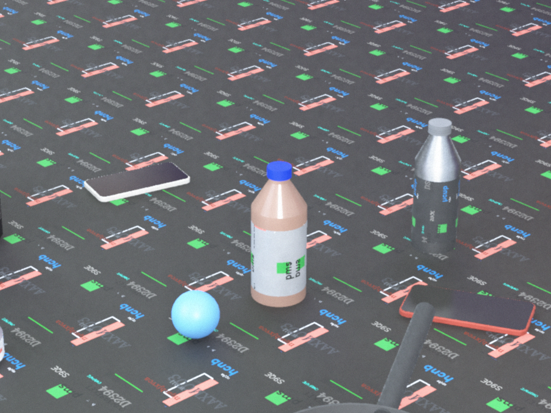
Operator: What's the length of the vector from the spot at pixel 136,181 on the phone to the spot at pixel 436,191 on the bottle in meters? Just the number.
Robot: 0.47
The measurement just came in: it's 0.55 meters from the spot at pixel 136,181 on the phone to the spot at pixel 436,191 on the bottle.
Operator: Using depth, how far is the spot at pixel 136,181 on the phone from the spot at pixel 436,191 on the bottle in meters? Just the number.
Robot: 0.55
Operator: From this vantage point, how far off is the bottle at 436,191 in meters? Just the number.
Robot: 2.45
